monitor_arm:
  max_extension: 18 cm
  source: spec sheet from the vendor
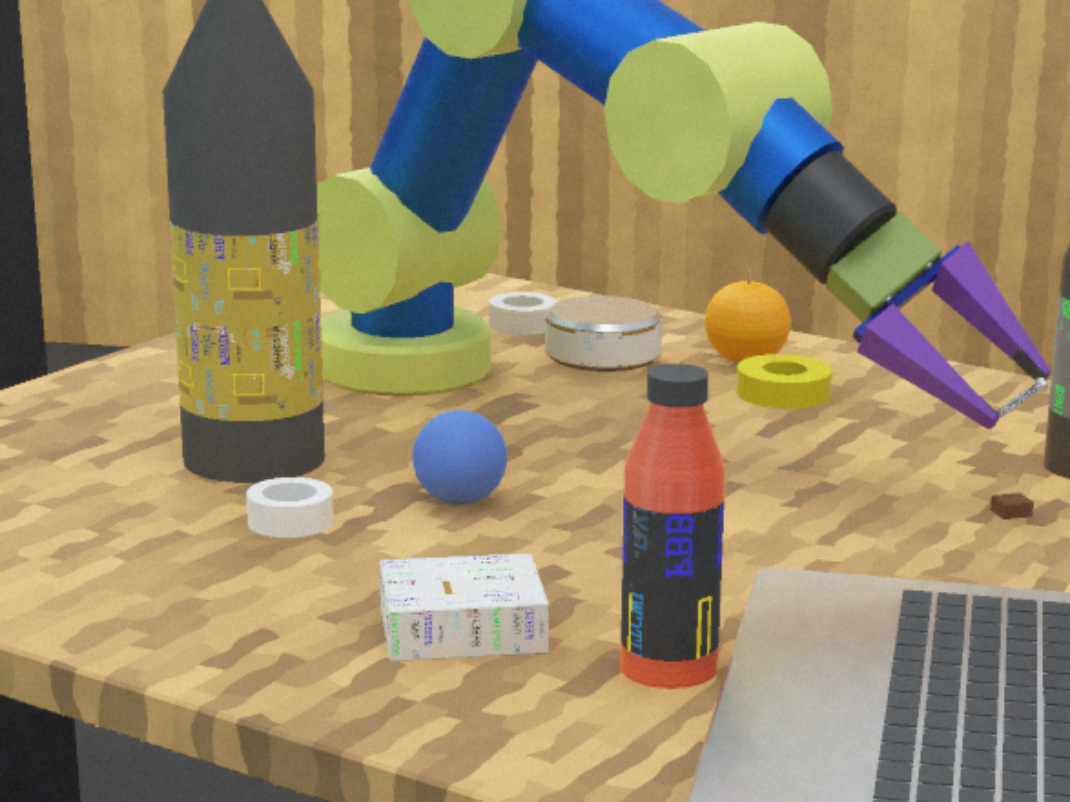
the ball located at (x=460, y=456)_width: 5 cm
